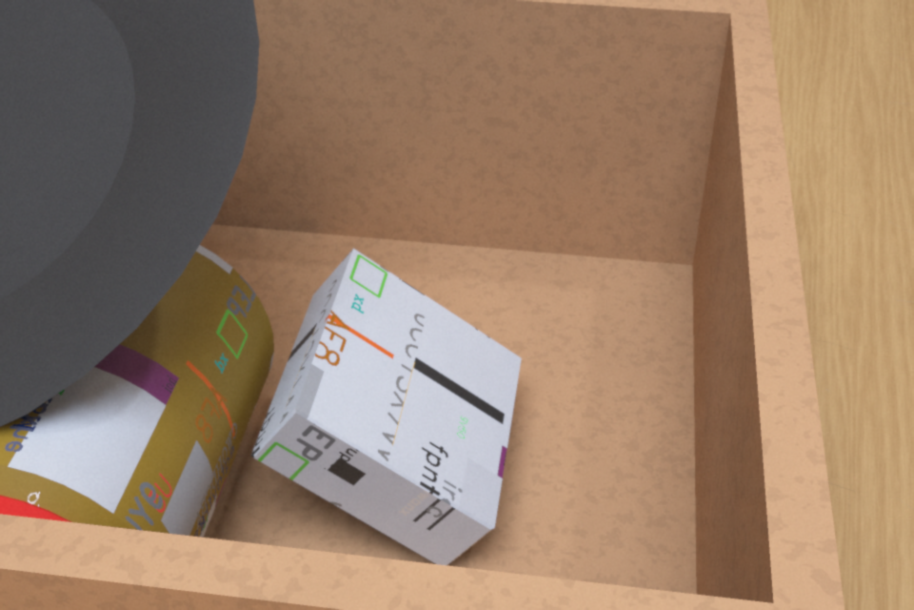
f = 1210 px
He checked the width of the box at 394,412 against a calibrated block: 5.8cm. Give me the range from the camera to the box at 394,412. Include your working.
Actual size = 5.8 cm, as given
Opposite edges: (293, 347), (503, 469)
Apparent size = √((503 − 293)² + (469 − 347)²) = 243 px
Distance = focal length × actual size / apparent size = 1210 × 5.8 / 243 = 28.9 cm
